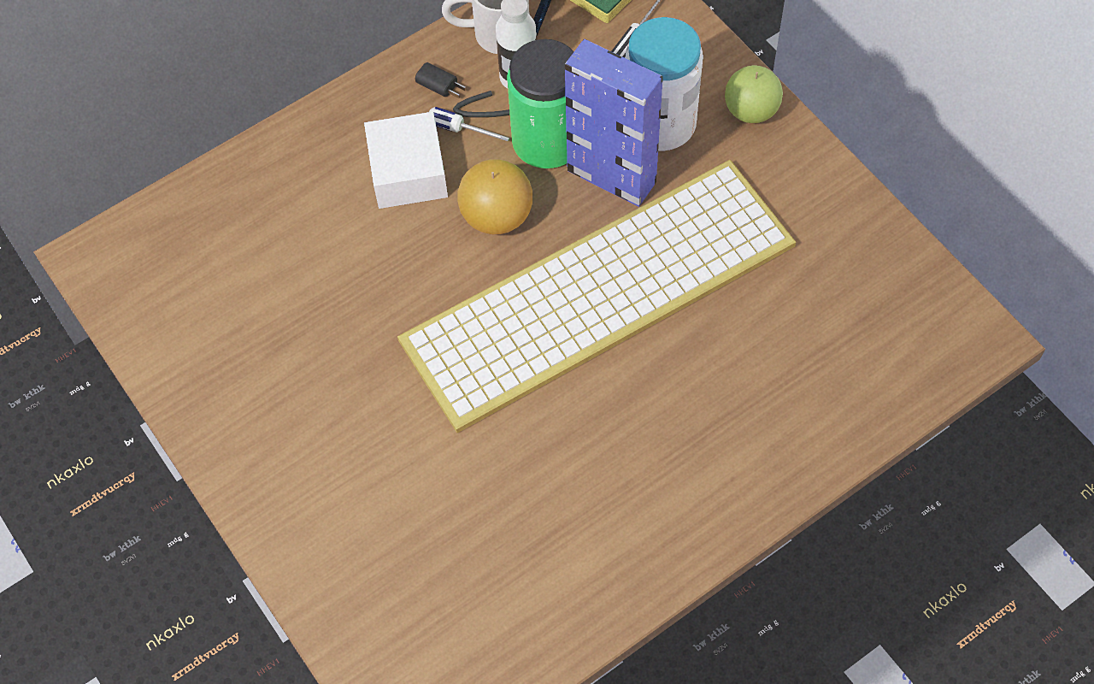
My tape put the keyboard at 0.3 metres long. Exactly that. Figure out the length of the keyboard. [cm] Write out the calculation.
Physical size ≈ 30.0 cm (given)
Answer: 30.0 cm
